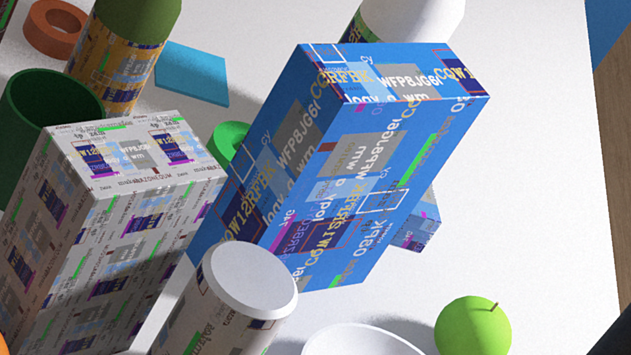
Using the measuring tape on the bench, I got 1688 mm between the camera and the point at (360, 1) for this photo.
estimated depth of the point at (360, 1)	1688 mm.
